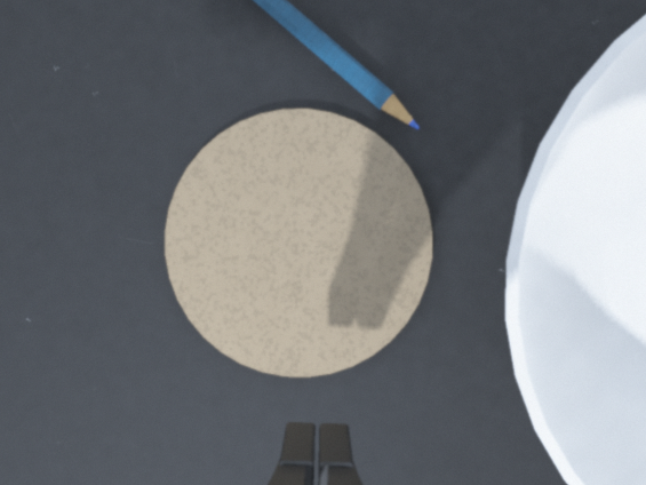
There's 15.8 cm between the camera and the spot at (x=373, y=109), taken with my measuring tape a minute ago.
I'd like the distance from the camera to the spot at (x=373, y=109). According to the information above, 15.8 cm.
